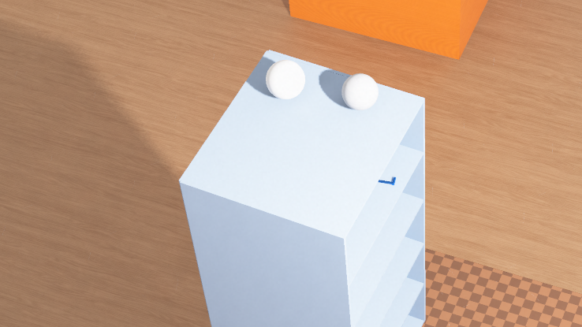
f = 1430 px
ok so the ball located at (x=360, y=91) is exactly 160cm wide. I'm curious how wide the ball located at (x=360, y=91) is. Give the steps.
160cm can't be right, so I'll go by the picture.
Distance: about 239.9 cm
Edge pixels: (347, 79), (372, 105)
Apparent span = sqrt((372 - 347)^2 + (105 - 79)^2) = 36 px
Physical span = distance * apparent span / focal length = 239.9 * 36 / 1430 = 6.0 cm
